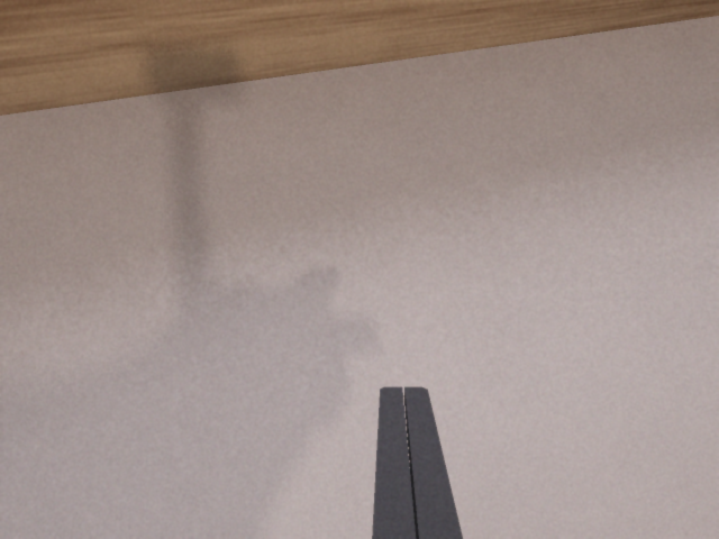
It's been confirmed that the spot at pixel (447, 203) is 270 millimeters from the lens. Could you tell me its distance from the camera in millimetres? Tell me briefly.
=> 270 millimeters, as you mentioned.
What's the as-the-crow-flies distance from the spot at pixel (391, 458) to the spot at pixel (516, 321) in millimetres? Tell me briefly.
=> Straight line: 138 millimeters.
